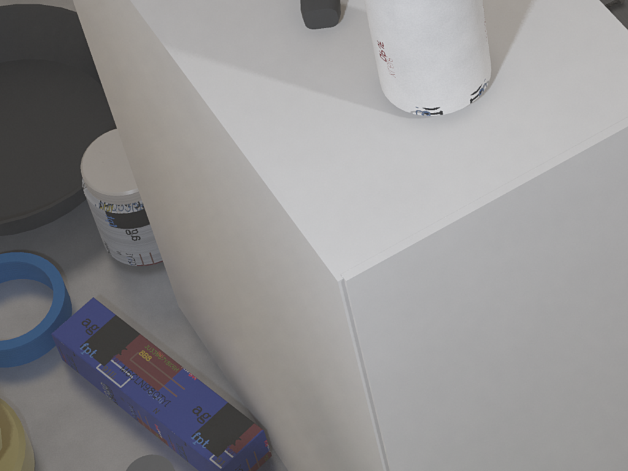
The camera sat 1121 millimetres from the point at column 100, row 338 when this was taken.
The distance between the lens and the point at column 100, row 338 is 1121 millimetres.
